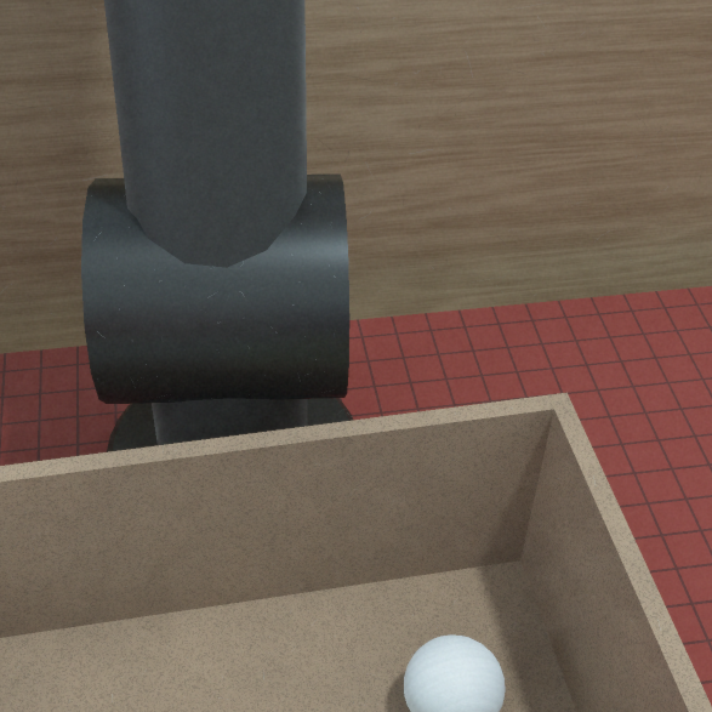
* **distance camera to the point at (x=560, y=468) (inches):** 20.7
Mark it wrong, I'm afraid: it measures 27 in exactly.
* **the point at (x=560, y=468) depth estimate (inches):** 27
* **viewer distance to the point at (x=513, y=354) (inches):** 37.3
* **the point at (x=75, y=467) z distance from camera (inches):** 25.3
